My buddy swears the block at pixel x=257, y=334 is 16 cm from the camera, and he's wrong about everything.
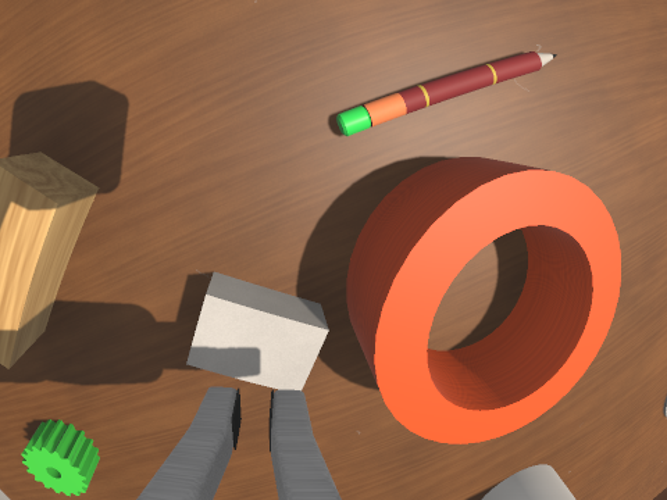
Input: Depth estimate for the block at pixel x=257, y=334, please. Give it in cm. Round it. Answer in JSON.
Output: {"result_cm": 14}
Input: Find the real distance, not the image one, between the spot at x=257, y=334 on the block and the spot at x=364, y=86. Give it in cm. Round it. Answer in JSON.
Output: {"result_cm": 10}
